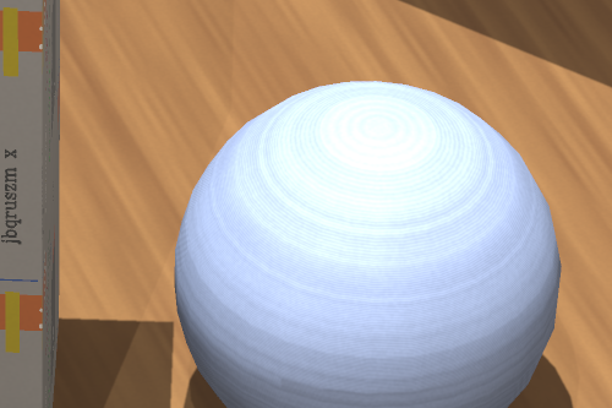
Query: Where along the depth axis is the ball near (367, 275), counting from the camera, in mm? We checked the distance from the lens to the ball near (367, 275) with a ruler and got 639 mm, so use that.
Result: 639 mm.
